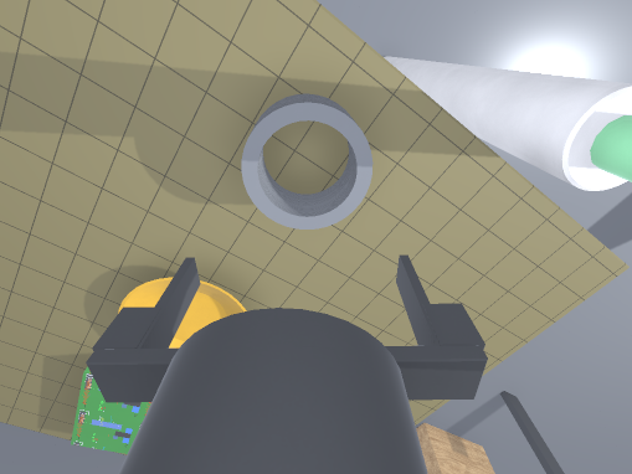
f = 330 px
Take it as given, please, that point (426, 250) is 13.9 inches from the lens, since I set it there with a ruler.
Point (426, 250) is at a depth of 13.9 inches.
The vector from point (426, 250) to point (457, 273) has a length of 2 inches.
